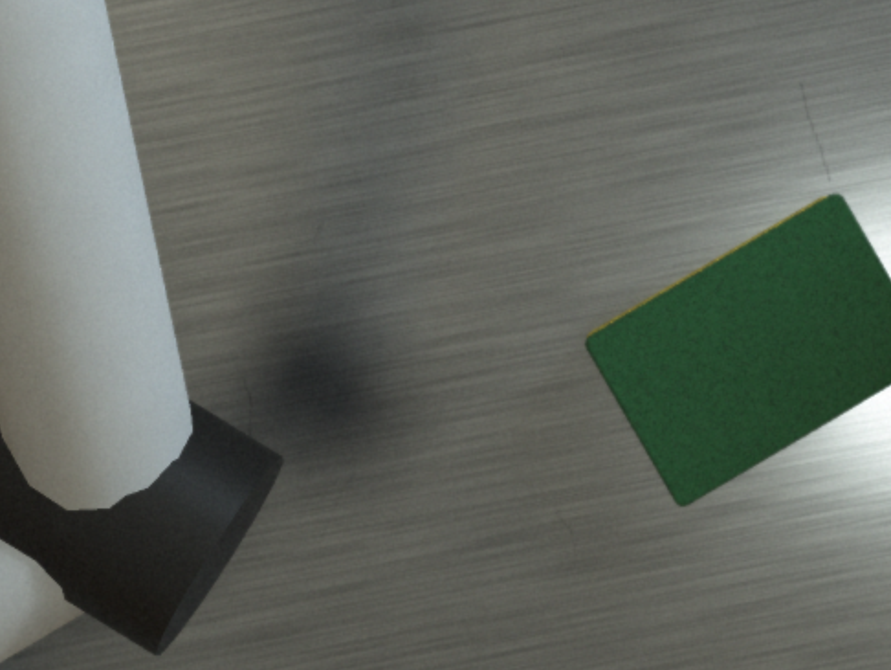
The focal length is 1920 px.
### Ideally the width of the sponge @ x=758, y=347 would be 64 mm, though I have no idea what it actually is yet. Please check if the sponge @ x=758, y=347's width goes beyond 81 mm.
Nope

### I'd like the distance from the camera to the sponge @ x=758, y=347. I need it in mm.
611

